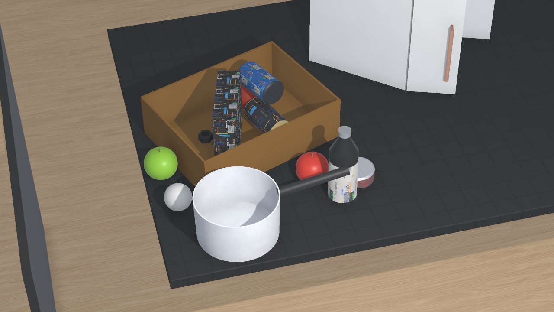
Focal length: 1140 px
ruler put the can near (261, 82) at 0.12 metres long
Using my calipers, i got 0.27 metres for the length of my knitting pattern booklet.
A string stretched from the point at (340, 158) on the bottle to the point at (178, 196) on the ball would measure 0.36 metres.
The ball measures 0.06 metres across.
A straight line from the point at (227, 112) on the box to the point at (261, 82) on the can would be 0.14 metres long.
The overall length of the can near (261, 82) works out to 0.12 metres.
